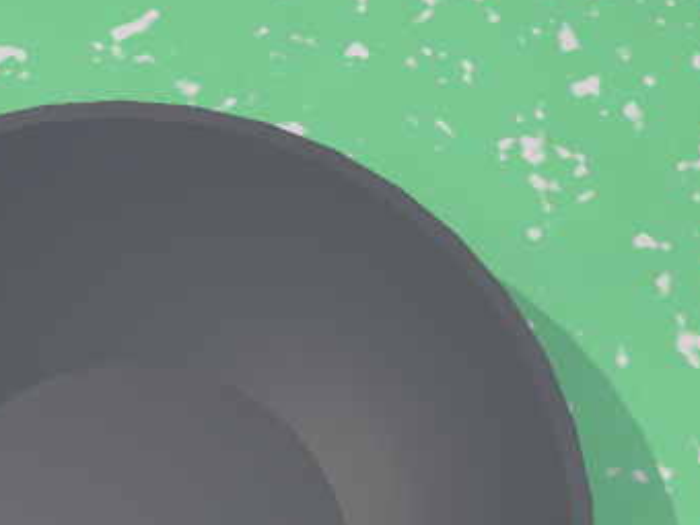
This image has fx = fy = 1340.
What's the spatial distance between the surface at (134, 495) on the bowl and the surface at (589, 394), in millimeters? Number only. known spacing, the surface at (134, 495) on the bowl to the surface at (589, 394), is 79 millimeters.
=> 79
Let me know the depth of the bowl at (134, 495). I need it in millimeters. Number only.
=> 209
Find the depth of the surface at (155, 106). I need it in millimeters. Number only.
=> 204
